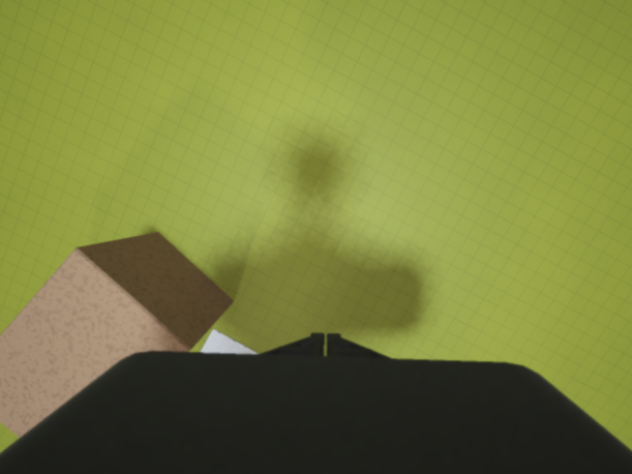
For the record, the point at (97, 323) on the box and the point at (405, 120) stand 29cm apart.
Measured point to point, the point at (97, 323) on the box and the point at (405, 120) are 29cm apart.
